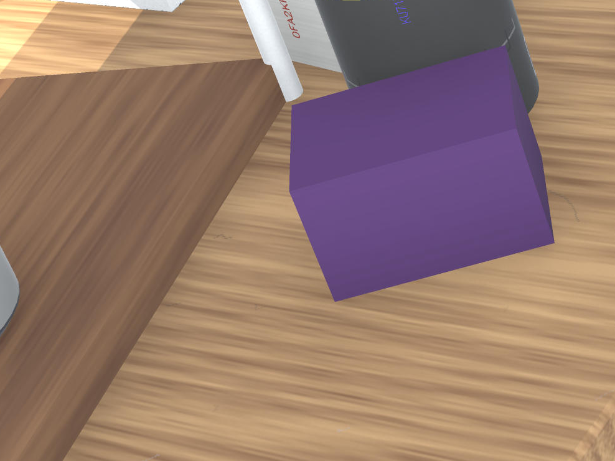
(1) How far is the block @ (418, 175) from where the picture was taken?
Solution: approx. 0.64 m
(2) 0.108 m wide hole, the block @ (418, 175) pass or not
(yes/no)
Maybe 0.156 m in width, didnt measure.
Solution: yes
